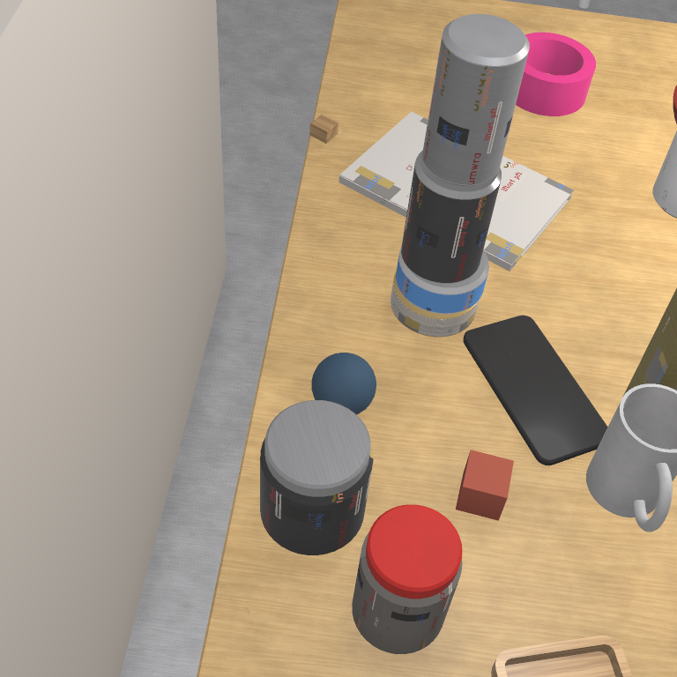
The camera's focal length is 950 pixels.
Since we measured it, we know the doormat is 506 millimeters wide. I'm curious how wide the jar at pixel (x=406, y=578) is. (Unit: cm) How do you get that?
Distance ≈ 65.0 cm
Opposite edges: (359, 563), (453, 595)
Span in pixels = sqrt((453 - 359)^2 + (595 - 563)^2) = 99 px
Real span = distance * span in pixels / focal length = 65.0 * 99 / 950 = 6.8 cm
